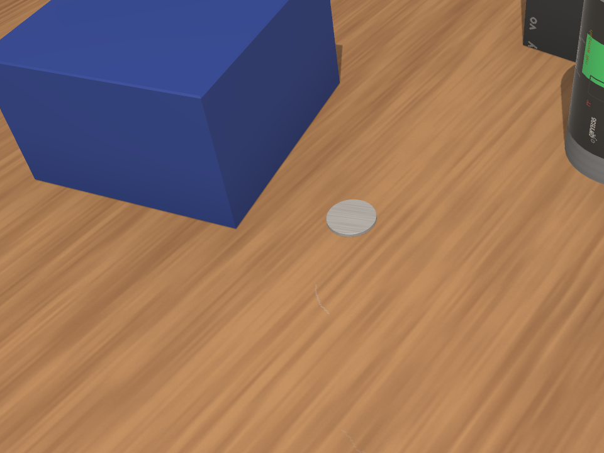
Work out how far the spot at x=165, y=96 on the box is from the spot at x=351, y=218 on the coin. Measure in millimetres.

105 millimeters.

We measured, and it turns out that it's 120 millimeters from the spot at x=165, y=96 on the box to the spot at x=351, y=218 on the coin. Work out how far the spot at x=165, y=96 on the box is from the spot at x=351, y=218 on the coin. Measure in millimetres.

120 millimeters.

